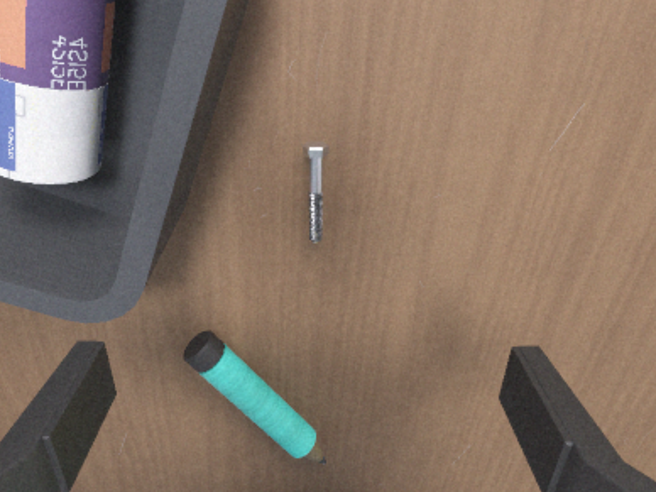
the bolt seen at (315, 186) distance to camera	6.5 inches.
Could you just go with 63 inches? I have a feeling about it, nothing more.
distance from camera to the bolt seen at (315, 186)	6.5 inches.
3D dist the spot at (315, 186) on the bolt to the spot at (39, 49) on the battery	3.5 inches.
